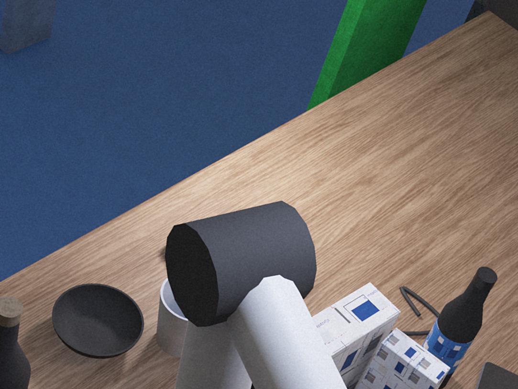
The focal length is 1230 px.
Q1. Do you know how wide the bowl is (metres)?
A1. 0.13

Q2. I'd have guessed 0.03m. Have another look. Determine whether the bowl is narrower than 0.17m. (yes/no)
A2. Yes.

